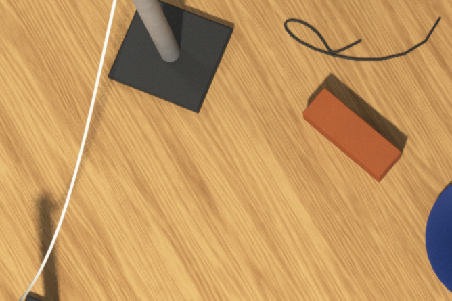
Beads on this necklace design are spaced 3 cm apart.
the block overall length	12 cm
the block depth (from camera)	191 cm
